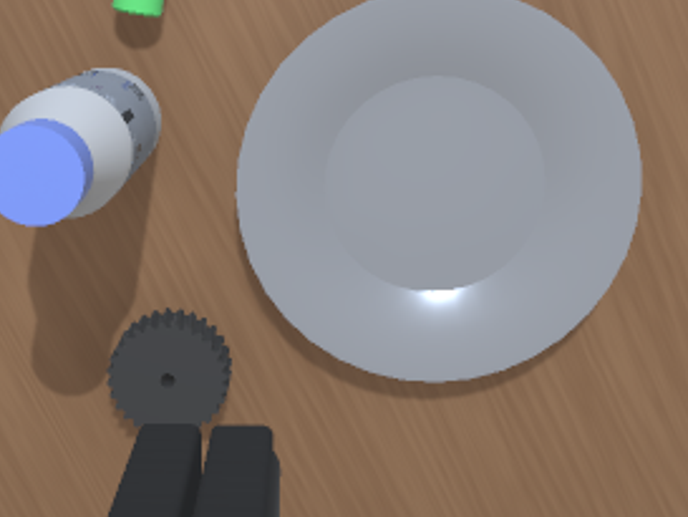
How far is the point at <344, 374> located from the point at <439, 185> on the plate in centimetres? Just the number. 9.1
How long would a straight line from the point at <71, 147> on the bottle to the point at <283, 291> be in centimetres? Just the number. 13.4
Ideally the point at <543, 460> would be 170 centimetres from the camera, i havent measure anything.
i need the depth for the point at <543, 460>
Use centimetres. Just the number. 43.6
